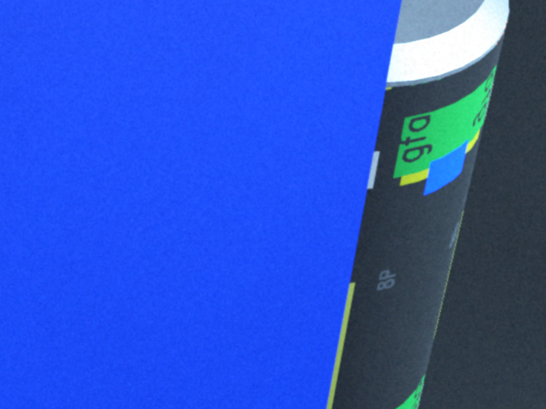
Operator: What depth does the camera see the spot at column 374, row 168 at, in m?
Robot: roughly 0.299 meters
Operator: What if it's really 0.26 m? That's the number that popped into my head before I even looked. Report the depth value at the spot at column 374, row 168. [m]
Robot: roughly 0.299 meters
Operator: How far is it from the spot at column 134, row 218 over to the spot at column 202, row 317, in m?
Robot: roughly 0.028 meters
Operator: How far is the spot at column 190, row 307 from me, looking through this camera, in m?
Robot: roughly 0.233 meters
